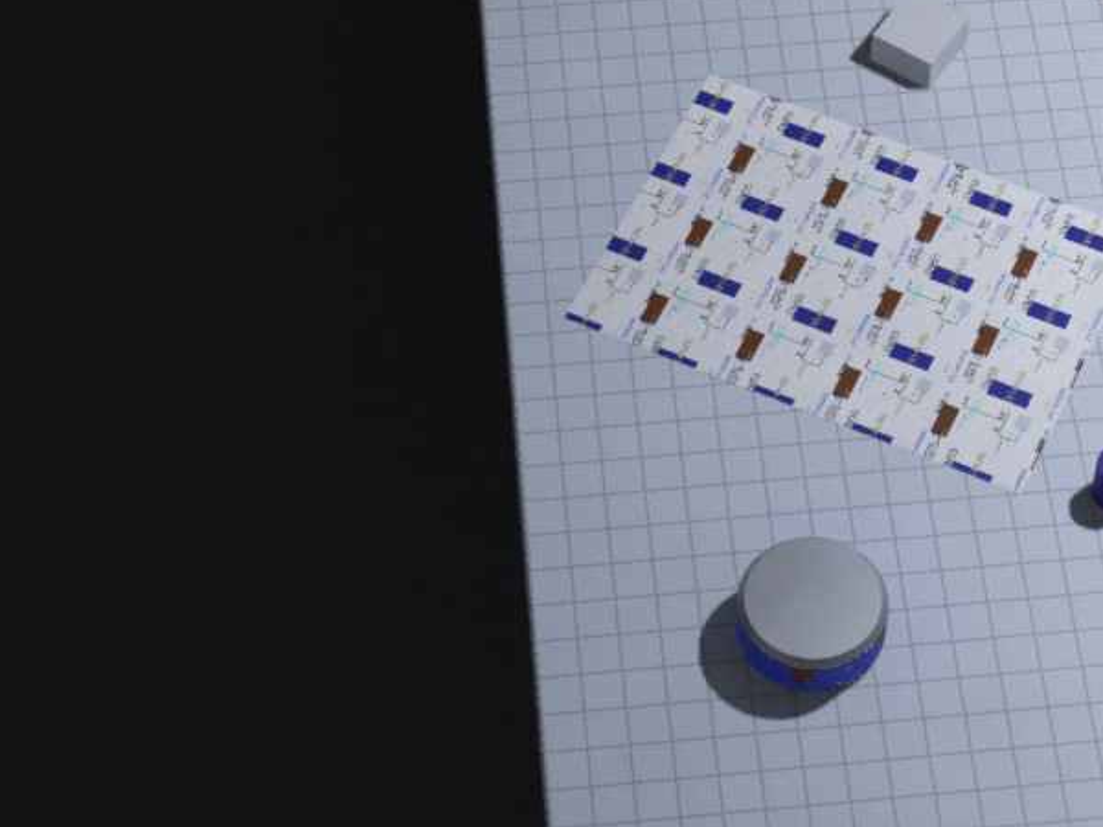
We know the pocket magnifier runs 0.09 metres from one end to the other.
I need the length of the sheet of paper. 0.29 metres.
